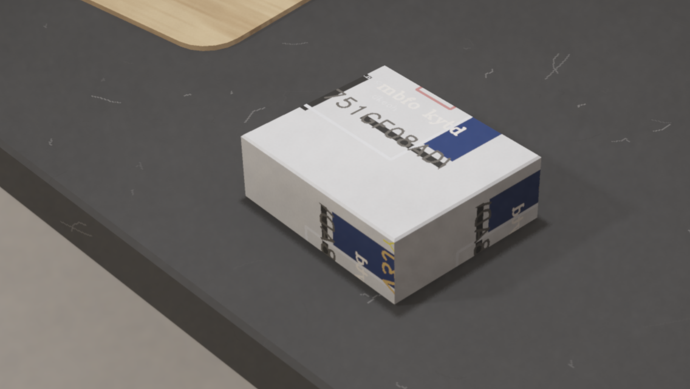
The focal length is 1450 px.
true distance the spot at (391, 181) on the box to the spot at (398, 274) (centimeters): 3.5
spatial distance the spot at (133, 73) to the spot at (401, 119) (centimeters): 14
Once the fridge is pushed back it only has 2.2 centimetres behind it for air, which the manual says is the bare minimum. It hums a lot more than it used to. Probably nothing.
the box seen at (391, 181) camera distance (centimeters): 50.2
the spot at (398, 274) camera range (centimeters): 48.7
